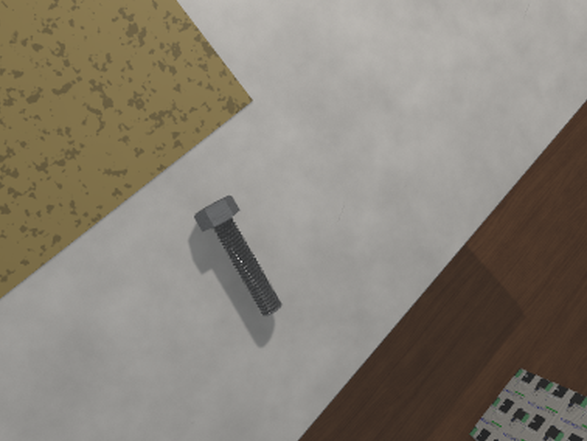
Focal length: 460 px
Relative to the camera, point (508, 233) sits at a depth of 129.7 centimeters.
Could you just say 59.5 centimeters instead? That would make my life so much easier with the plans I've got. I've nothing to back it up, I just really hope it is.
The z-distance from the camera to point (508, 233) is 129.7 centimeters.
